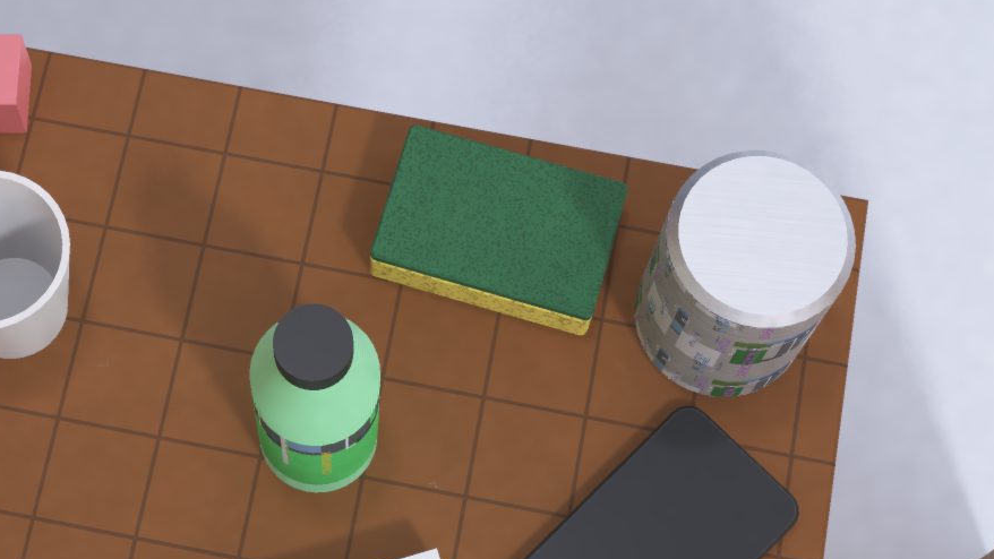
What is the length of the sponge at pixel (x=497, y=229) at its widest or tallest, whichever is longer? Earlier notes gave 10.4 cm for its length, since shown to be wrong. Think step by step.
Distance from the camera ≈ 92.9 cm
Edge pixels: (387, 197), (607, 260)
Size in the image = sqrt((607 - 387)^2 + (260 - 197)^2) = 229 px
Focal length ≈ 2150 px
Real size = distance from the camera * size in the image / focal length = 92.9 * 229 / 2150 = 9.9 cm
